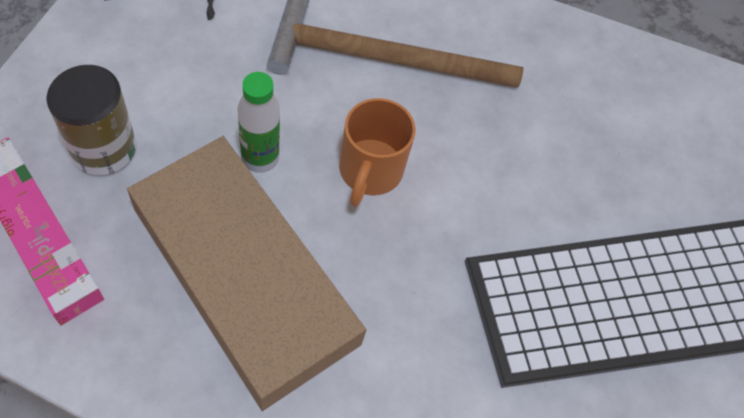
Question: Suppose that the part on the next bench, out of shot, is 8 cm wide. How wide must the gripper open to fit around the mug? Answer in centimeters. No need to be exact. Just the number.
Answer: 7

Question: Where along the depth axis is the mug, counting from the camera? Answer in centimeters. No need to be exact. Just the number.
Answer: 86

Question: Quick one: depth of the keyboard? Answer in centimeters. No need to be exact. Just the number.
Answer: 75

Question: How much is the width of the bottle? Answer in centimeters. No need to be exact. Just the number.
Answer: 4

